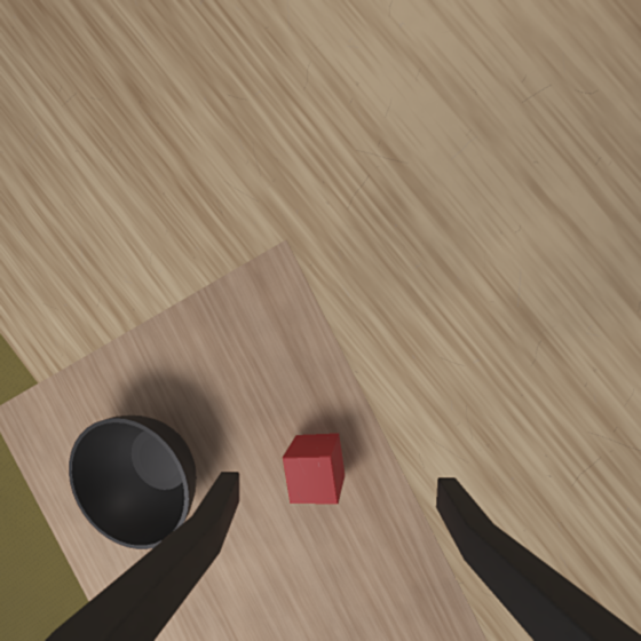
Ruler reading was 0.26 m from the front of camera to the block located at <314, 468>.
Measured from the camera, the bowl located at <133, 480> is 0.338 m away.
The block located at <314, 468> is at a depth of 0.26 m.
